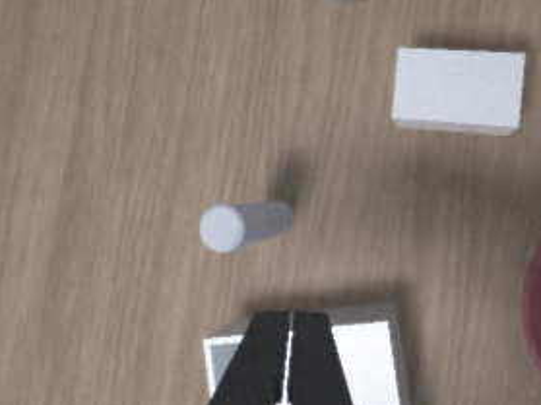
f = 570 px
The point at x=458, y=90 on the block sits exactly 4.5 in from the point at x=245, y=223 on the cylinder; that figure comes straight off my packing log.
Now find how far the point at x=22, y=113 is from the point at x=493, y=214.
11.4 in

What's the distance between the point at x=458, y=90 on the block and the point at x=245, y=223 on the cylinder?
4.5 in

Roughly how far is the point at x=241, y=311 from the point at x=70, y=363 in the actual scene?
4.5 in

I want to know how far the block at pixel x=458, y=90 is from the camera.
9.9 in

